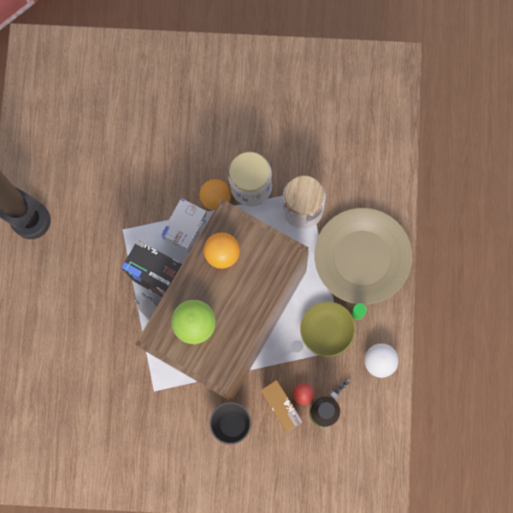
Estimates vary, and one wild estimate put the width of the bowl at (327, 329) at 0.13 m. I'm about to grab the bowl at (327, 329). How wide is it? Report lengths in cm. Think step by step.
Depth: about 205.5 cm
Edges: (308, 348), (346, 310)
Apparent span = sqrt((346 - 308)^2 + (348 - 310)^2) = 54 px
Focal length: about 1020 px
Actual span = depth * apparent span / focal length = 205.5 * 54 / 1020 = 10.9 cm
